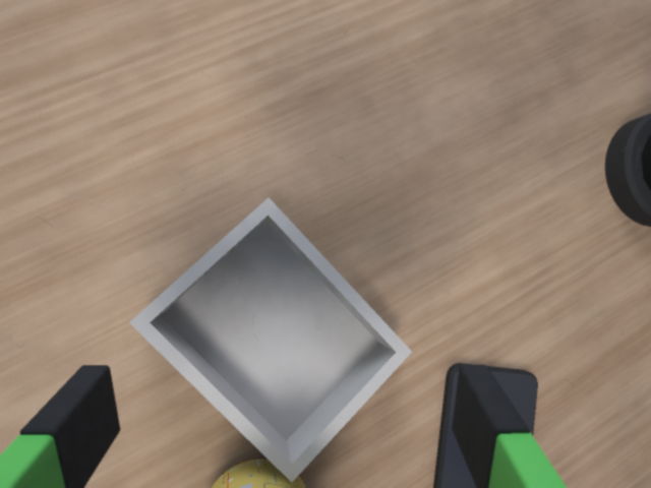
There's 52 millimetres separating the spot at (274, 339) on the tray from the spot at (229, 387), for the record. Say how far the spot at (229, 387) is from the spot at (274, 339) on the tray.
52 millimetres
